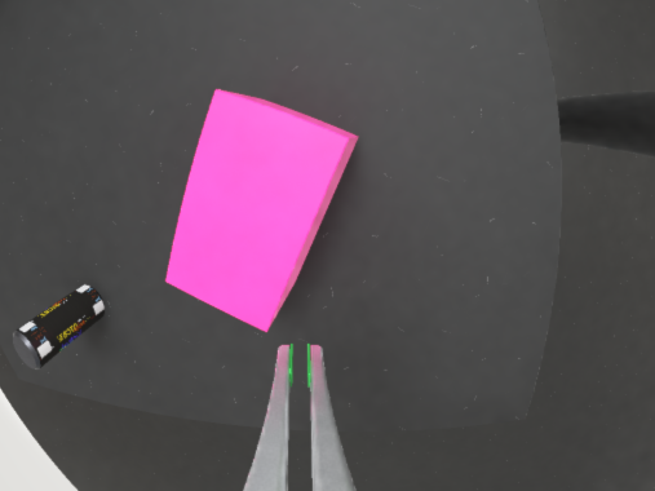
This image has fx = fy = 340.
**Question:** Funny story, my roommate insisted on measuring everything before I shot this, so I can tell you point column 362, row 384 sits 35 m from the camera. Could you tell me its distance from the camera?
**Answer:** About 35.4cm, going by the photo. Is 35 m a typo?

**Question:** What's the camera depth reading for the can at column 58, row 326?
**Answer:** Approximately 29.8cm.

